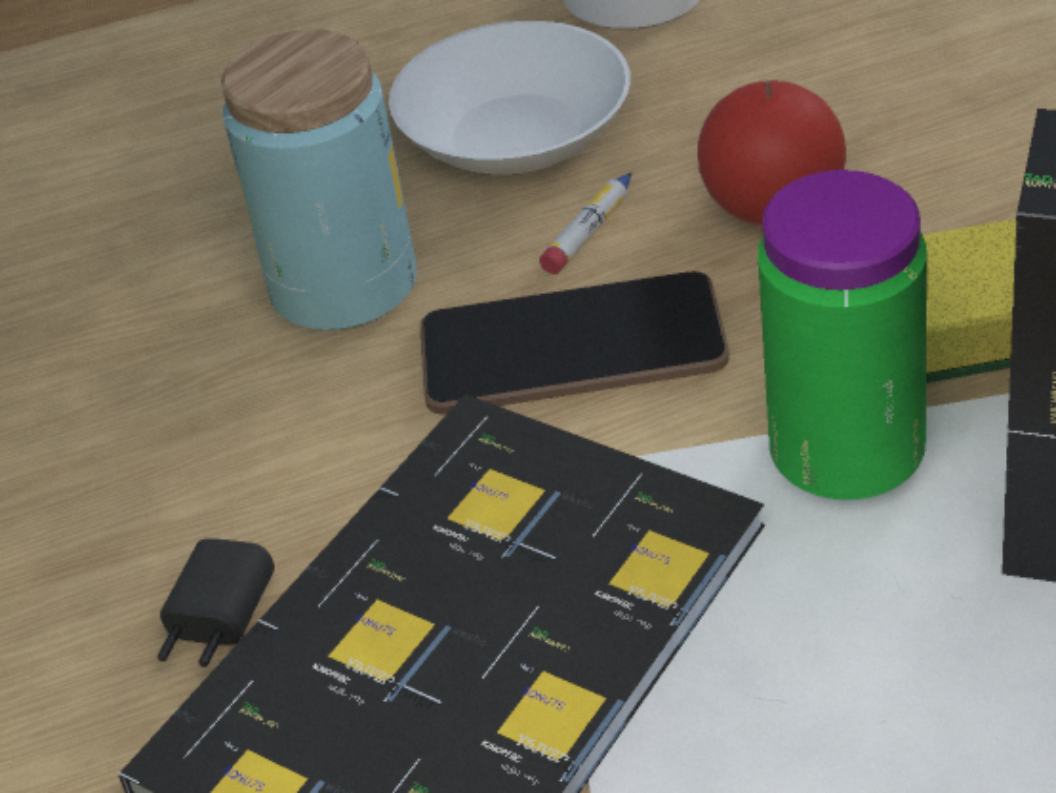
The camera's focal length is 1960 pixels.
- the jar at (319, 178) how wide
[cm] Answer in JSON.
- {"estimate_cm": 7.5}
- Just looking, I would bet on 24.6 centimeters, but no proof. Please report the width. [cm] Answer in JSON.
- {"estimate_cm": 7.5}
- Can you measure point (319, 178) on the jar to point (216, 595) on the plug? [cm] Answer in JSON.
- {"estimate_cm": 20.9}
